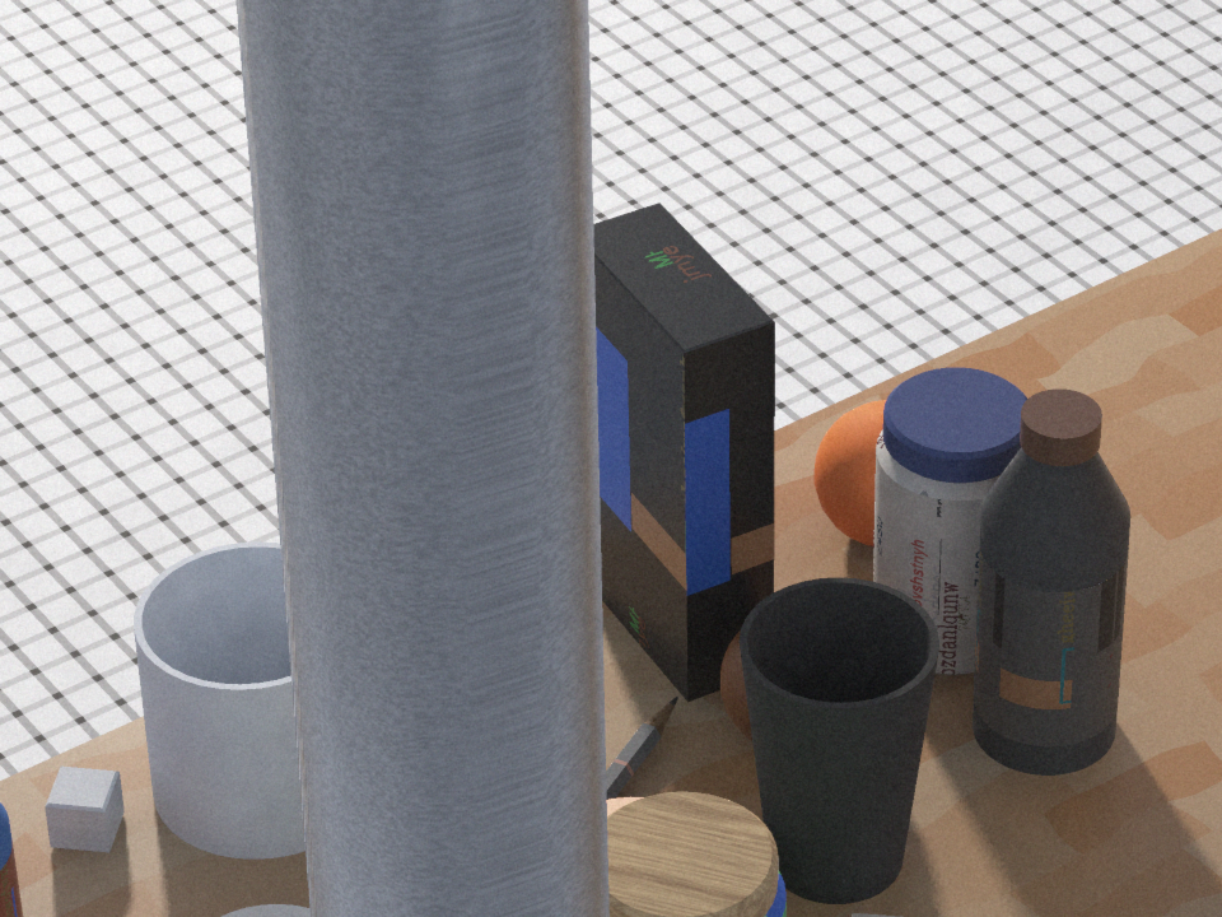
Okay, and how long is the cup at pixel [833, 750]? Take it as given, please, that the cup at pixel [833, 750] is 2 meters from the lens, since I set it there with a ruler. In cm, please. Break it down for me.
Depth = 200.0 cm (as stated)
Endpoints: (830, 578), (873, 896)
Apparent size = sqrt((873 - 830)**2 + (896 - 578)**2) = 321 px
Focal length ~ 4380 px
True size = depth * apparent size / focal length = 200.0 * 321 / 4380 = 14.7 cm
